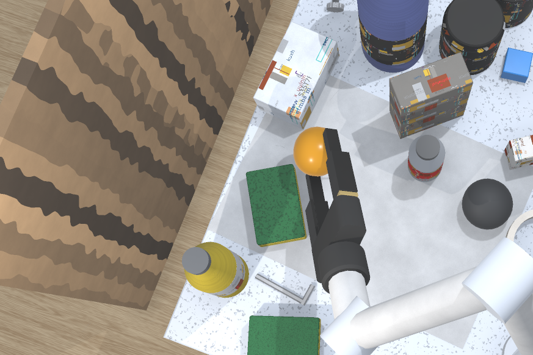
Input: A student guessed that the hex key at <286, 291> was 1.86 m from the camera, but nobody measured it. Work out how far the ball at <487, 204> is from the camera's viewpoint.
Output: 1.38 m.
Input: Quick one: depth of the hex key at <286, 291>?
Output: 1.42 m.
